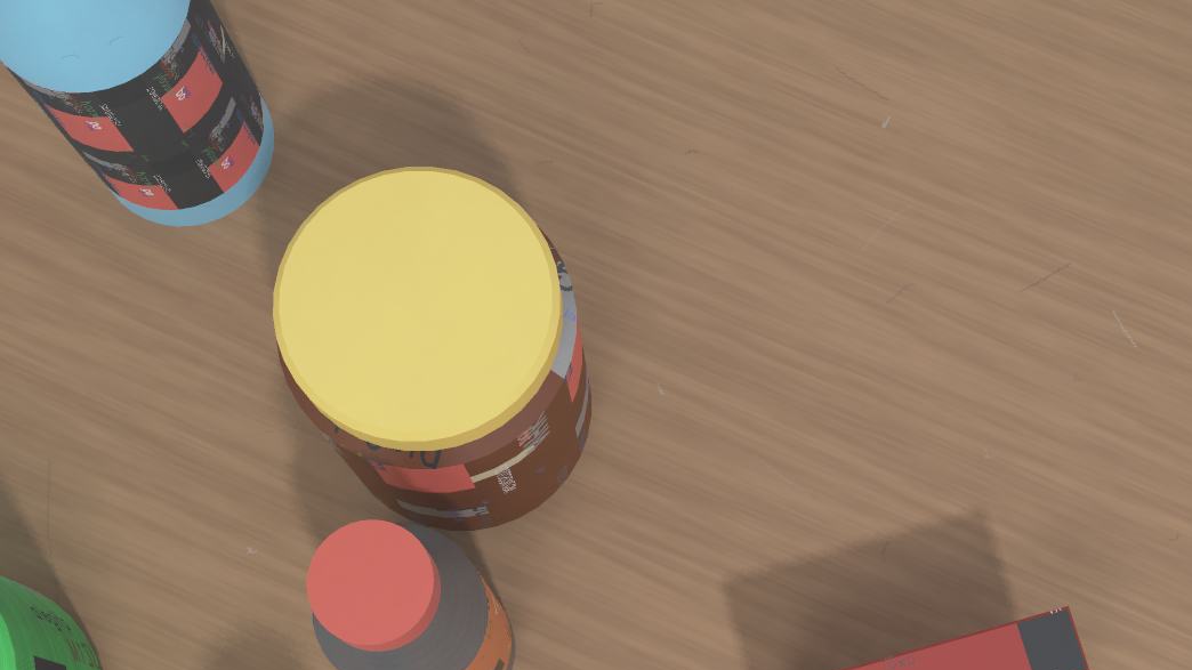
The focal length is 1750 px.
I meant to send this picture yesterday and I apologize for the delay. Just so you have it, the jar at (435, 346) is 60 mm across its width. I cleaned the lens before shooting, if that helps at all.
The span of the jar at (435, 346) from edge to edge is 60 mm.
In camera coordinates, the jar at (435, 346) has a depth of 342 mm.
